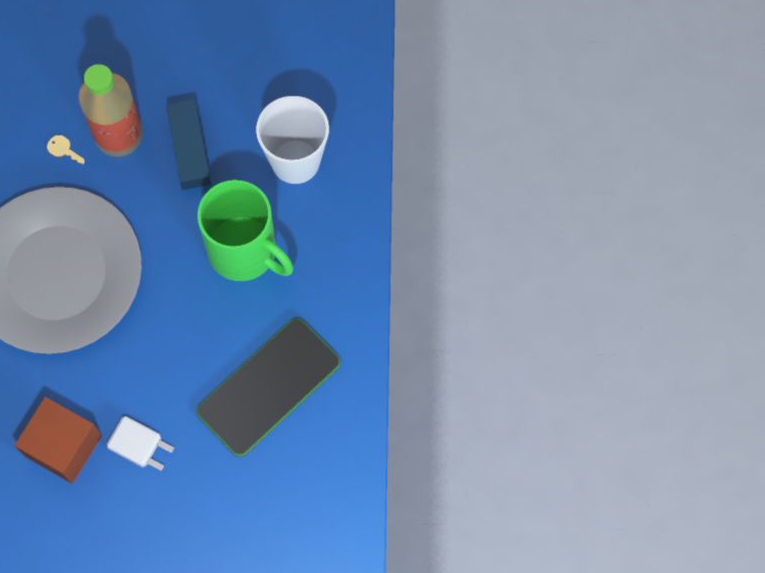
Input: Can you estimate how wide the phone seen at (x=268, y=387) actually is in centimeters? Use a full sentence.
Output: Edge to edge, the phone seen at (x=268, y=387) spans 8 centimeters.
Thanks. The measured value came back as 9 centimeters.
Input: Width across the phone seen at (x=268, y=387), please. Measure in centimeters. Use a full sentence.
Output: The span of the phone seen at (x=268, y=387) from edge to edge is 9 centimeters.
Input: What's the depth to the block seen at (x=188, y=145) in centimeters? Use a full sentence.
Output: Relative to the camera, the block seen at (x=188, y=145) sits at a depth of 210 centimeters.
